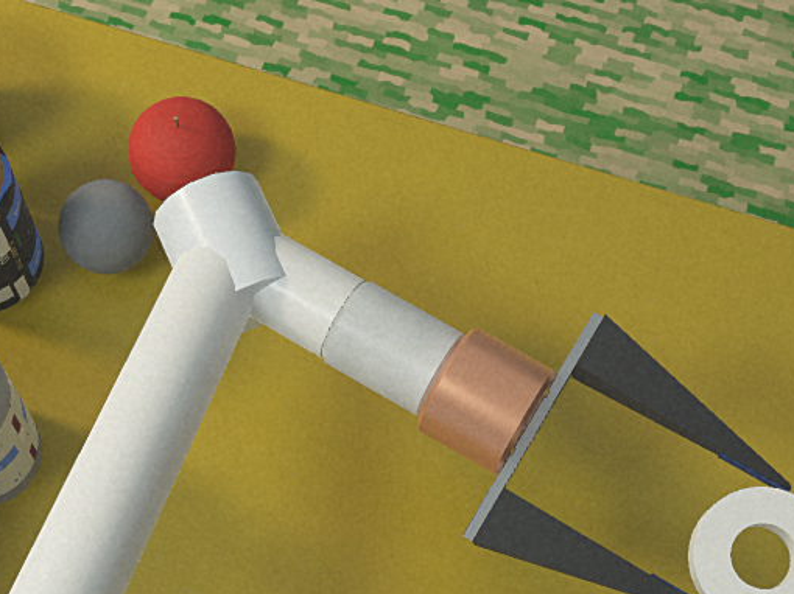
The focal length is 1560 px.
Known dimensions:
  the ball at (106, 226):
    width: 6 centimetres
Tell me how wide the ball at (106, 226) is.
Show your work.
Actual size = 6.0 cm (as stated)
Answer: 6.0 cm
